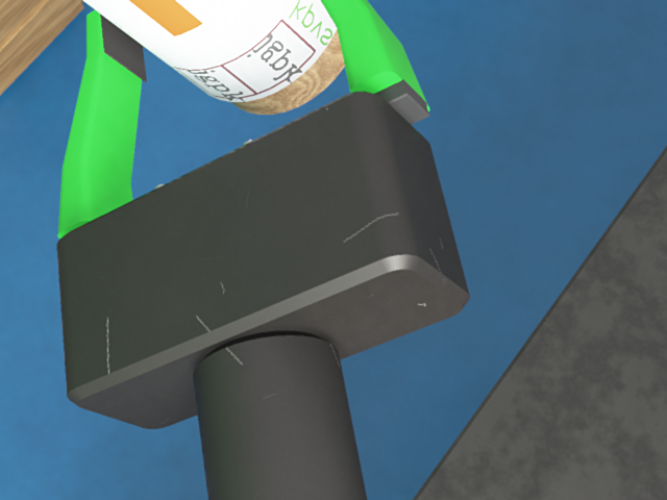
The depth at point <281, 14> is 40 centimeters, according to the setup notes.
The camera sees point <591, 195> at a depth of 139.6 centimeters.
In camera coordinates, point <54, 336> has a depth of 133.7 centimeters.
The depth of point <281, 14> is 40 centimeters.
